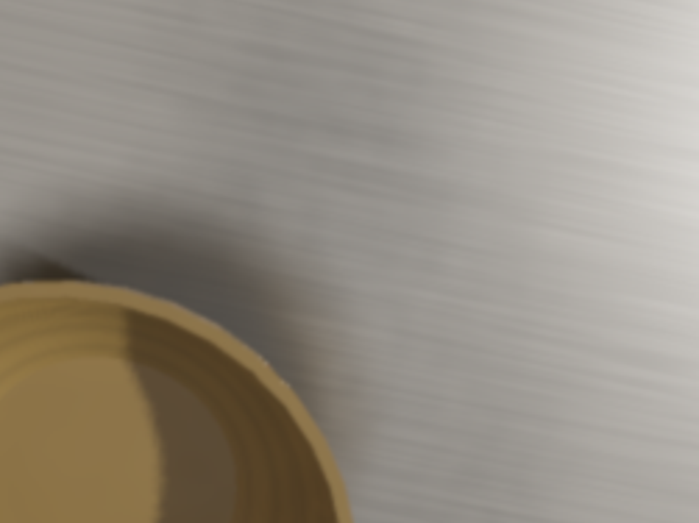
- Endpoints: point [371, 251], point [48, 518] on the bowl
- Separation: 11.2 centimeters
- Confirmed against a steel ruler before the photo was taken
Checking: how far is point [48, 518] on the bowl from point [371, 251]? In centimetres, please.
11.2 centimeters, going by the figure you gave.
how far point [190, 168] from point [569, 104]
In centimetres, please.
I get 9.4 centimeters.
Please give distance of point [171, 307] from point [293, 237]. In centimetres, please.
Straight line: 4.9 centimeters.
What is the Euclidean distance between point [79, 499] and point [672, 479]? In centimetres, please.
15.7 centimeters
